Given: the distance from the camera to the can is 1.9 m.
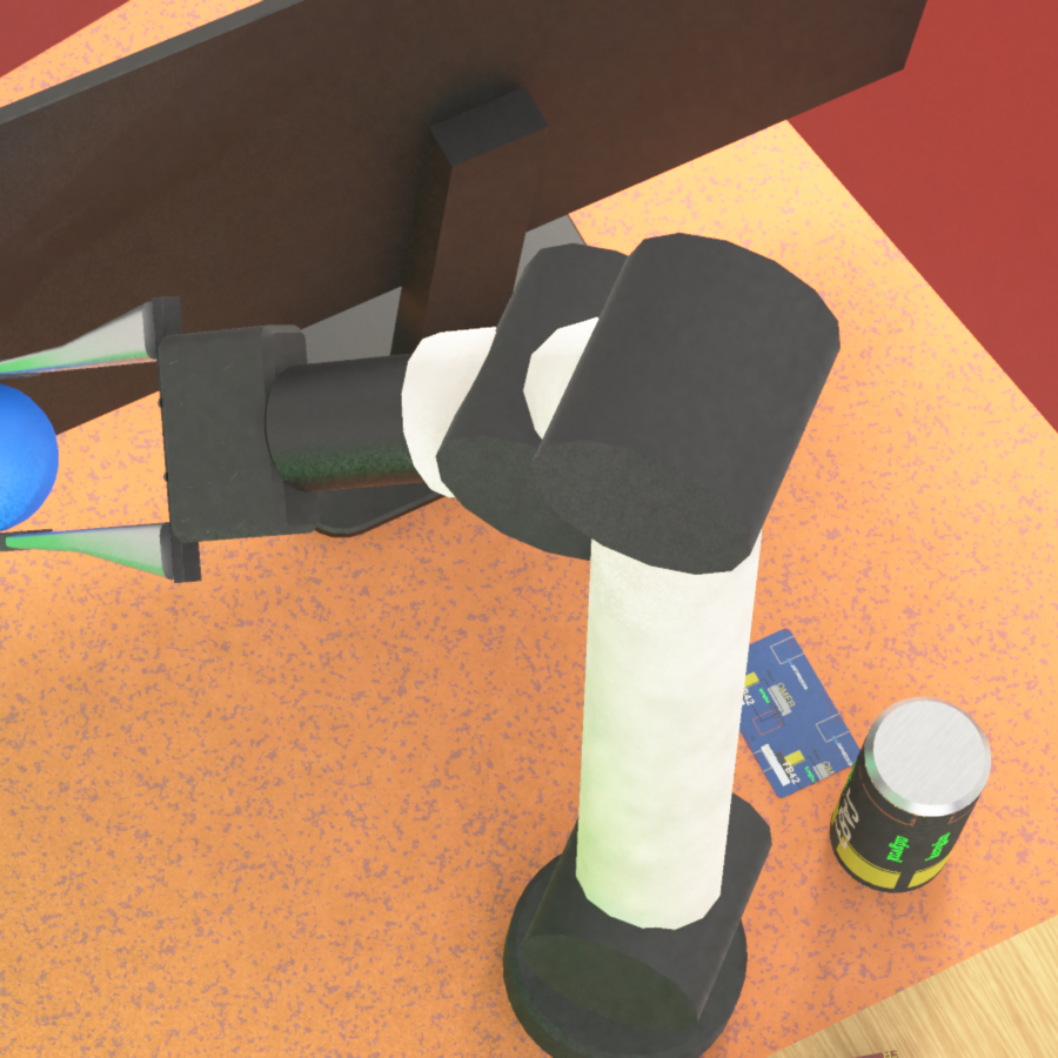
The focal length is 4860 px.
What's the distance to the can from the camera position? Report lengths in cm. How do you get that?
Distance ≈ 190.0 cm (given)
Answer: 190.0 cm
